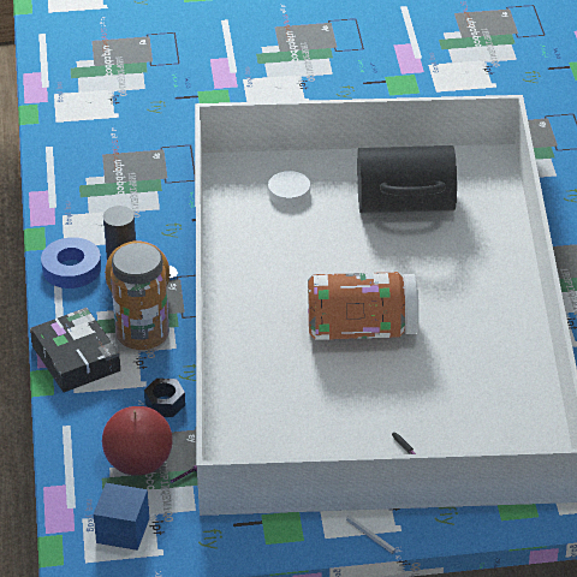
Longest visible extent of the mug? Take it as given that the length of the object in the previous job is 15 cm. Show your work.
Distance from the camera ≈ 245.8 cm
Endpoints: (357, 180), (456, 177)
Size in pixels = √((456 − 357)² + (180 − 177)²) = 99 px
Focal length ≈ 2100 px
Actual size = distance from the camera × size in pixels ÷ focal length = 245.8 × 99 ÷ 2100 = 11.6 cm
